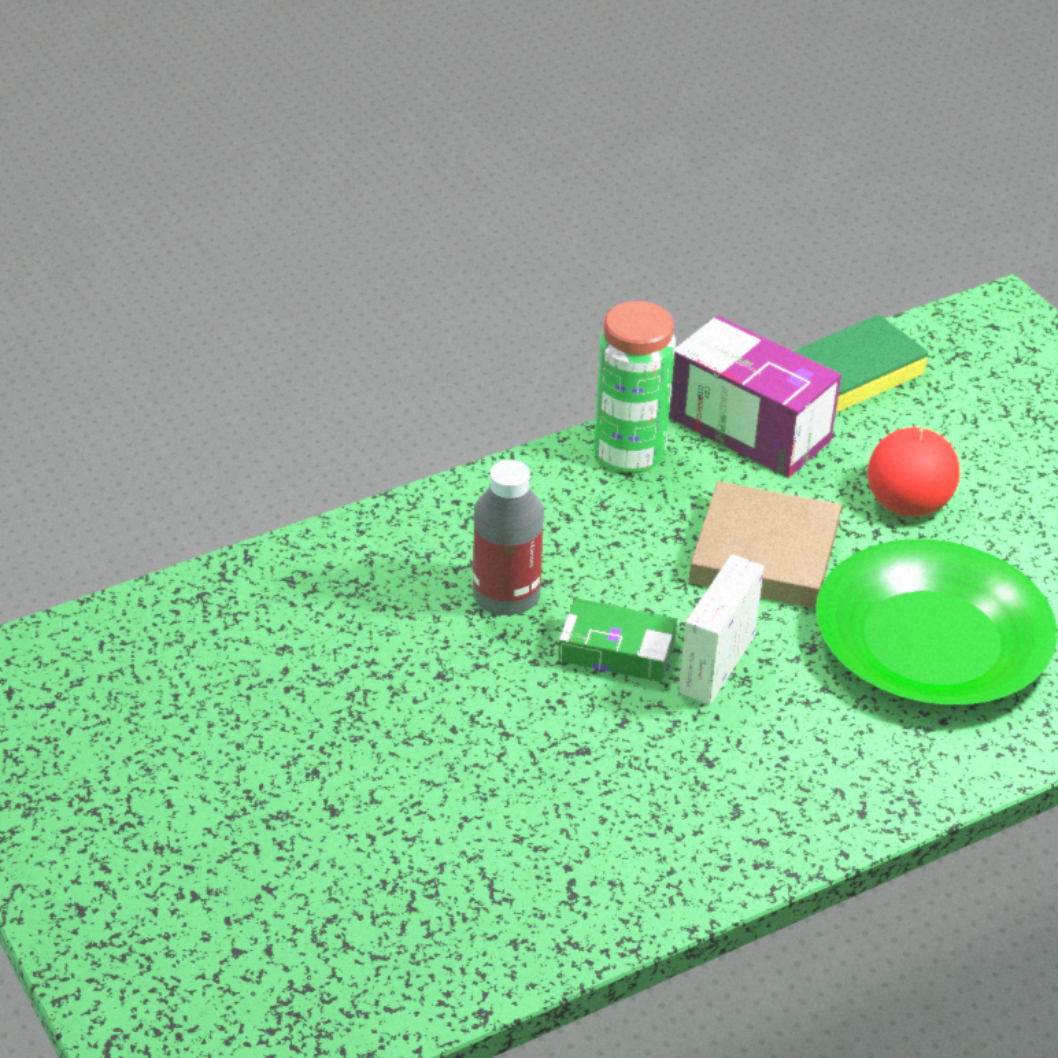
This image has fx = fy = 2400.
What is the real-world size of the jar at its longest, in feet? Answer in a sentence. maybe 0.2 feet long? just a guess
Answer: Along its longest axis, the jar measures 0.5 feet.
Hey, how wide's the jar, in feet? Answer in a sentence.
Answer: In reality, the jar is 0.2 feet wide.
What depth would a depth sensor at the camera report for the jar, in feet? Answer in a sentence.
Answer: Measured from the camera, the jar is 6.5 feet away.
